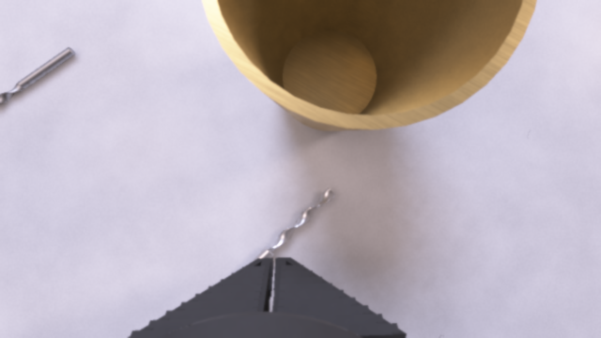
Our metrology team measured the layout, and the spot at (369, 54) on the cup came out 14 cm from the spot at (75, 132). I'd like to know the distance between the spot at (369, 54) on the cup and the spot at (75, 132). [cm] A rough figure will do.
Using the given value, 14 cm.
